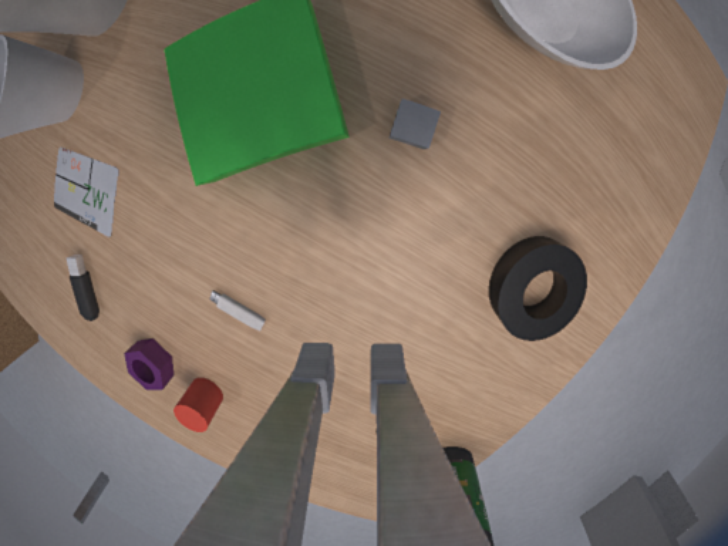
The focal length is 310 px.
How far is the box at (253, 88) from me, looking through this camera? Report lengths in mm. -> 127 mm
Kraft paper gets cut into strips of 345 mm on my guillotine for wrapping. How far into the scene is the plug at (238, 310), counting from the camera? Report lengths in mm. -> 192 mm
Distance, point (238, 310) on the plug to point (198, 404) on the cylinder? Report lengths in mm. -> 85 mm
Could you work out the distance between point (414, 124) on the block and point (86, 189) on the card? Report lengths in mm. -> 241 mm
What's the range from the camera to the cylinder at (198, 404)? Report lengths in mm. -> 198 mm
